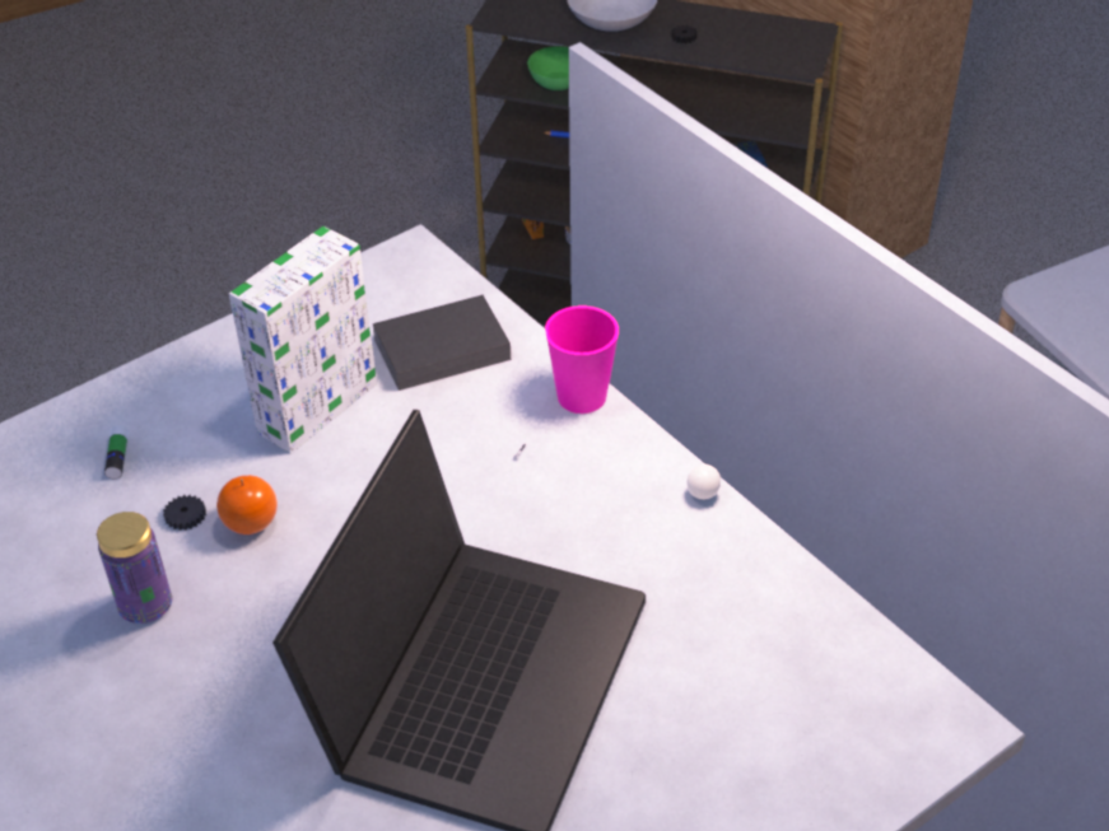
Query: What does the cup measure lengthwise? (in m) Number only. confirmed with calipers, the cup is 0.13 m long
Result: 0.13
